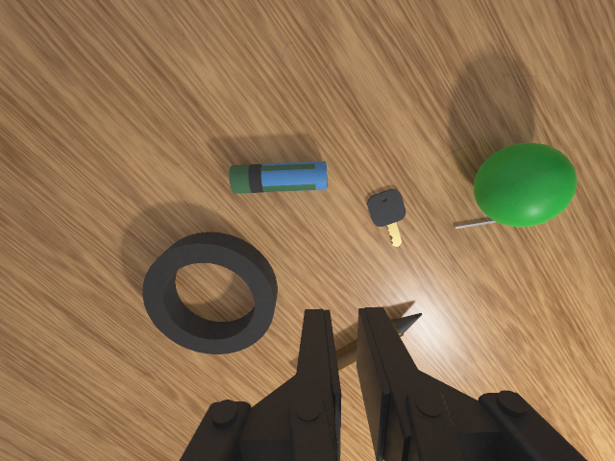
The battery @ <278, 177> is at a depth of 20.9 cm.
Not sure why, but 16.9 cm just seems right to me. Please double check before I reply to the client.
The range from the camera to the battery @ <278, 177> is 20.9 cm.
